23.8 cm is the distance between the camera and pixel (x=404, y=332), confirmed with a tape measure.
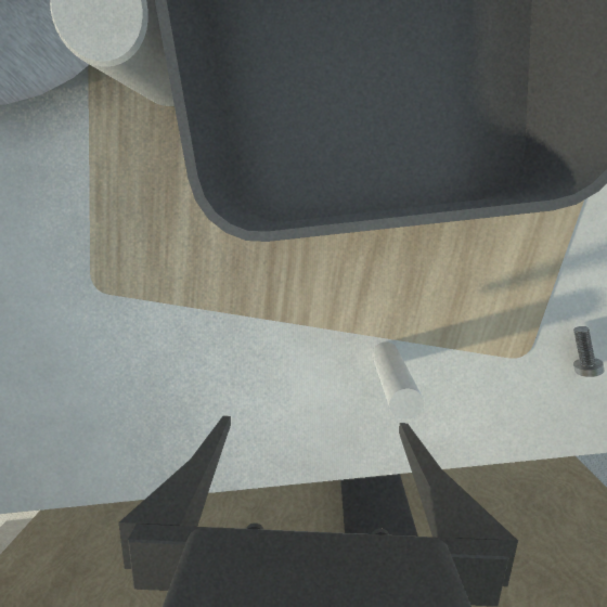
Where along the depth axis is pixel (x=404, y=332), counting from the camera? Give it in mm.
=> 238
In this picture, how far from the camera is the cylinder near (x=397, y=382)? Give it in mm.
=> 190
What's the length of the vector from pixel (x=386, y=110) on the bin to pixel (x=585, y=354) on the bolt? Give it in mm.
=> 191
